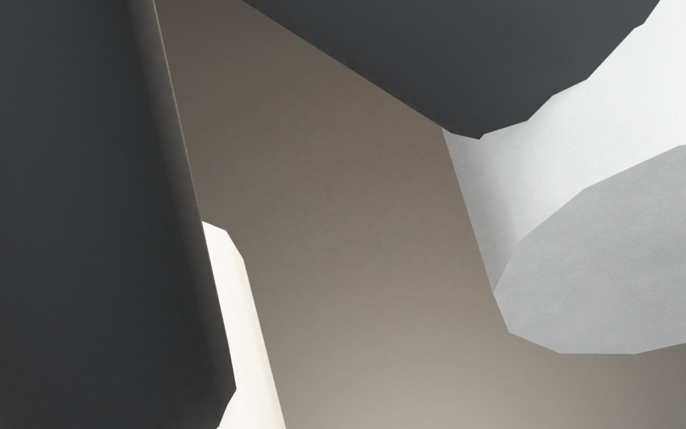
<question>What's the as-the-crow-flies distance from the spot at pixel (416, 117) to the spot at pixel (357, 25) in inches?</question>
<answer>21.7</answer>
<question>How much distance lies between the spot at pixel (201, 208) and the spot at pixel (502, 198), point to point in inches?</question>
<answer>19.8</answer>
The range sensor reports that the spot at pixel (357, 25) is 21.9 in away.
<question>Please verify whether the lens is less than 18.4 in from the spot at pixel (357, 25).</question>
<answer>No</answer>
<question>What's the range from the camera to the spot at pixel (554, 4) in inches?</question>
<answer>22.2</answer>
